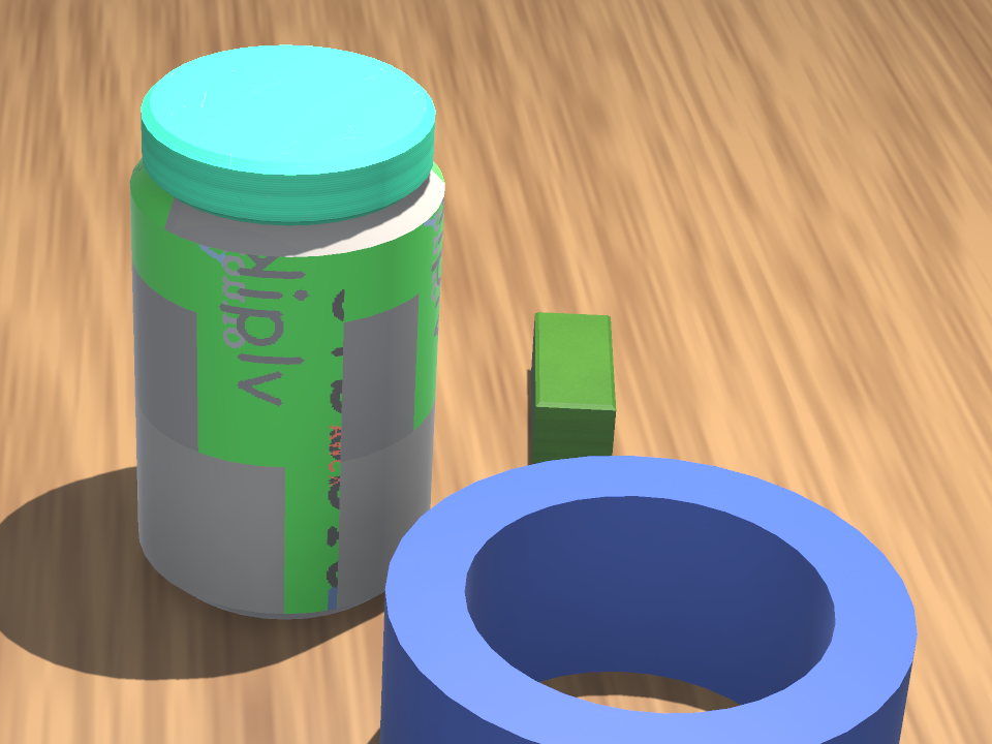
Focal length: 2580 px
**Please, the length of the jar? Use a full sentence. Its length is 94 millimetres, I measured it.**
The longest visible dimension of the jar is 94 millimetres.

